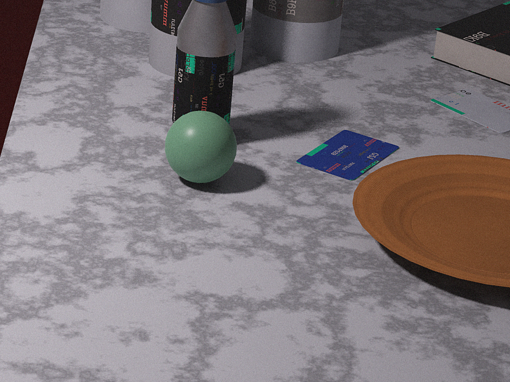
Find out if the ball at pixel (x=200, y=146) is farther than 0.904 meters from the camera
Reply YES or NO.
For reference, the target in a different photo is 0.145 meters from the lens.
YES.
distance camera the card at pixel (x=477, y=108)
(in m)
1.348 meters.
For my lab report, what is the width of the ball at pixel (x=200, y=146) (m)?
0.056 meters.
